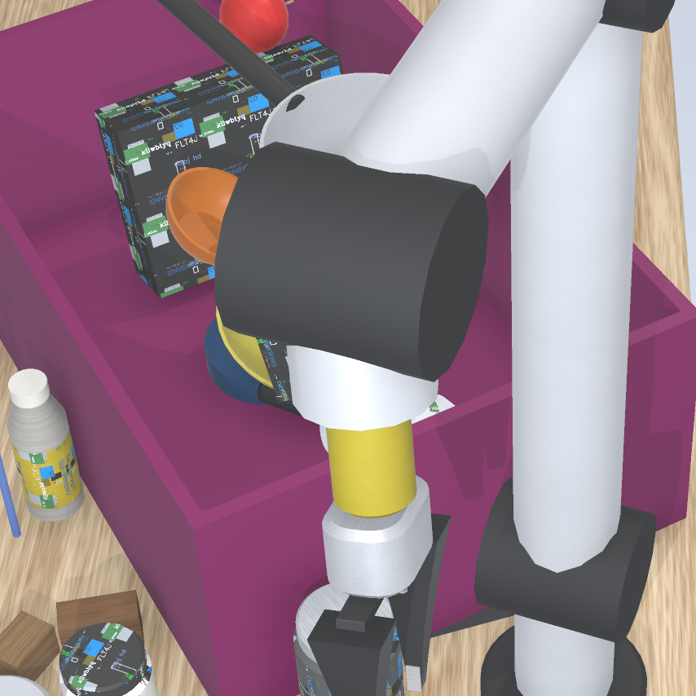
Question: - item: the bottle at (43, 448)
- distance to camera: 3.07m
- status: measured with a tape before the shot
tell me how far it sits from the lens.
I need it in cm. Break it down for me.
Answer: Depth = 307.0 cm (given)
Answer: 307.0 cm
